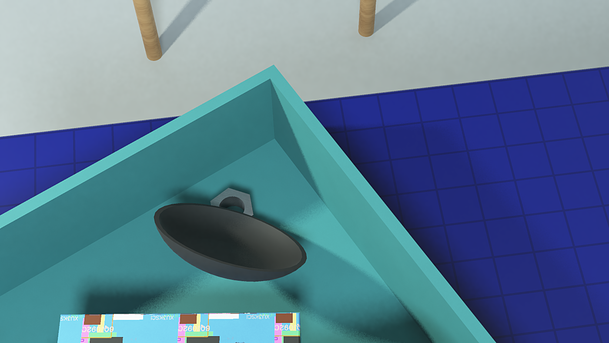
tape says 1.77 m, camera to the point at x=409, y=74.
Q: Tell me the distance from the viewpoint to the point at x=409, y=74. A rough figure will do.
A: 1.77 m
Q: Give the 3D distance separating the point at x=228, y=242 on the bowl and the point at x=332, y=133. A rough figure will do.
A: 0.12 m
